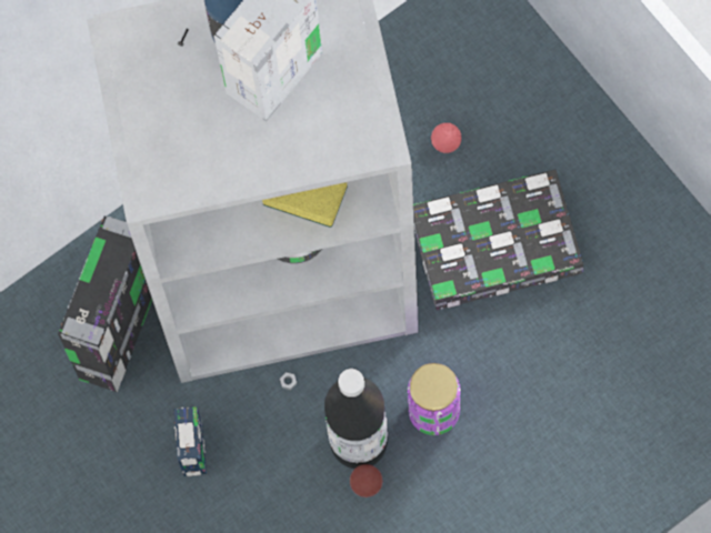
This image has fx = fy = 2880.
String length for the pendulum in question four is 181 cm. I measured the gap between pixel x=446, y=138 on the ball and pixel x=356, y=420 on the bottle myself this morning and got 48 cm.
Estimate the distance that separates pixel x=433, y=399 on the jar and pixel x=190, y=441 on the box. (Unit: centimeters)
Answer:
32 cm
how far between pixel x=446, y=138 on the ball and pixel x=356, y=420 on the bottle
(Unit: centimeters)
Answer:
48 cm
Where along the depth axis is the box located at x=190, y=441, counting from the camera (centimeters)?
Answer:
368 cm
